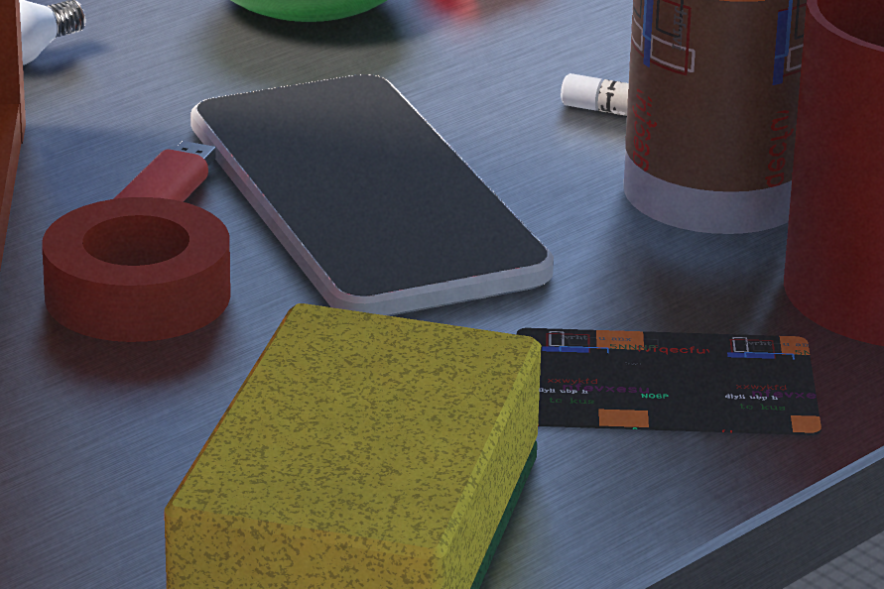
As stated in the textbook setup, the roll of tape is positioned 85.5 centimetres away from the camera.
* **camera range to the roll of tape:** 85.5 centimetres
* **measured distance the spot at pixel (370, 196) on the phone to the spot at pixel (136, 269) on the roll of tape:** 9.6 centimetres
